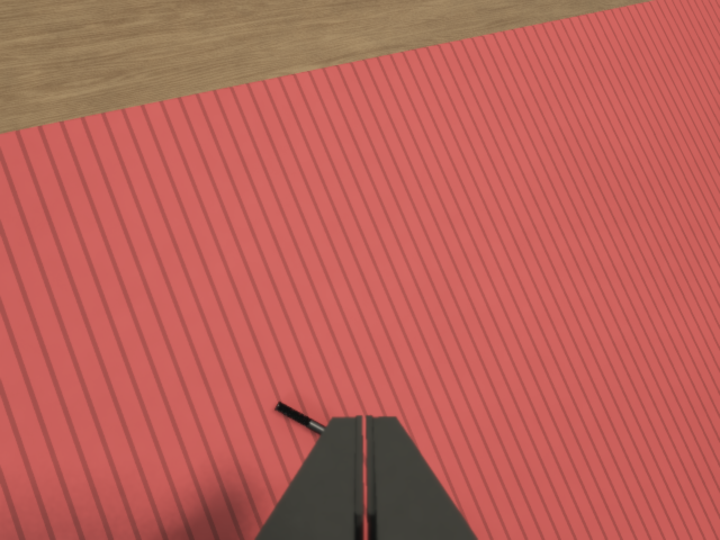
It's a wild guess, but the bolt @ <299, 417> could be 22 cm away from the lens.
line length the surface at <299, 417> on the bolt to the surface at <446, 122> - 19.7 cm
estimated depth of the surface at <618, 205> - 28.3 cm
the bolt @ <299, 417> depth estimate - 19.4 cm
